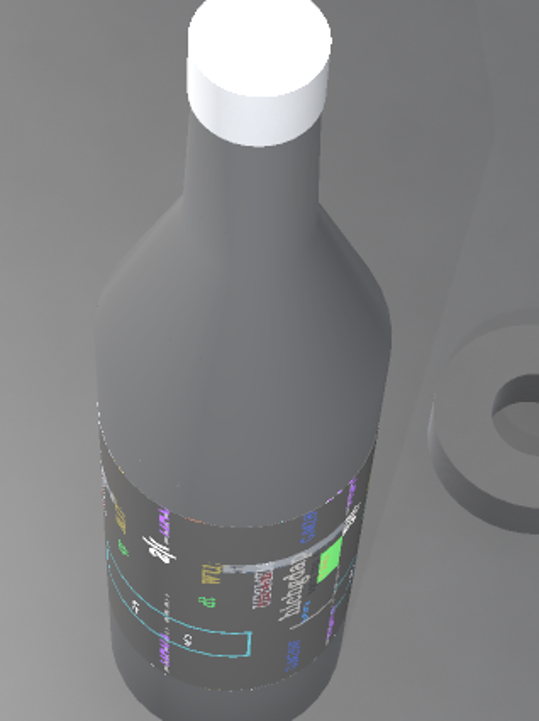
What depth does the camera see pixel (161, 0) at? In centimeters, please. 87
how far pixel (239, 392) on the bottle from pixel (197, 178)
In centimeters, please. 6.2
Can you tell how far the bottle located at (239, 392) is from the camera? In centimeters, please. 54.5
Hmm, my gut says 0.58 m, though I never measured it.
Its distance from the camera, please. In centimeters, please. 54.5
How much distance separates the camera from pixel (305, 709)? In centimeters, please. 72.2
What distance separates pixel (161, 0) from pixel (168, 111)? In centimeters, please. 5.2
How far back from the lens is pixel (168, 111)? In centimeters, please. 84.4
